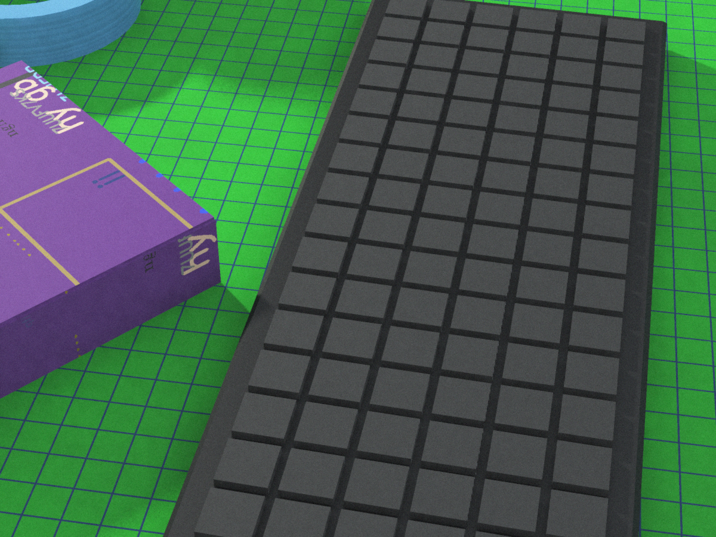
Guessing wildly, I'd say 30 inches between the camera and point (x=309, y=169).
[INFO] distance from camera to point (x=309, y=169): 19.6 inches
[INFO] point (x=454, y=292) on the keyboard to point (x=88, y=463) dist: 5.2 inches
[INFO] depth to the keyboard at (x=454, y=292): 17.6 inches
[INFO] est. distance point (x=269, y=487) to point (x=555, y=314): 4.5 inches
